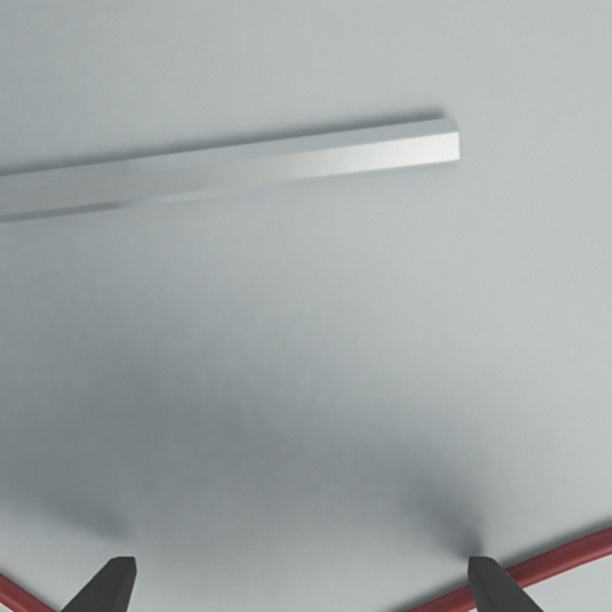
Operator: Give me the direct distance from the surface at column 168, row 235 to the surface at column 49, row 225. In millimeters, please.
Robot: 21 mm
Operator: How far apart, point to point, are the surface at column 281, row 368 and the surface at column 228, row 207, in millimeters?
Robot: 32 mm
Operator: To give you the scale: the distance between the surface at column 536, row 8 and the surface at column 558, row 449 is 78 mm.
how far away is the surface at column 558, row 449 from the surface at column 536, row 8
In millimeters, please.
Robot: 78 mm
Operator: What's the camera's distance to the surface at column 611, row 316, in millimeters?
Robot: 99 mm
